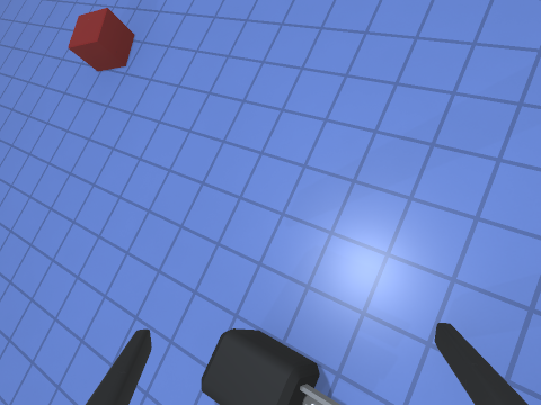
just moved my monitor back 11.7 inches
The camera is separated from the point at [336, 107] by 7.6 inches.
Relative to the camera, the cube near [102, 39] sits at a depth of 9.9 inches.
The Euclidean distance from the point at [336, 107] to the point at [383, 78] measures 1 inch.
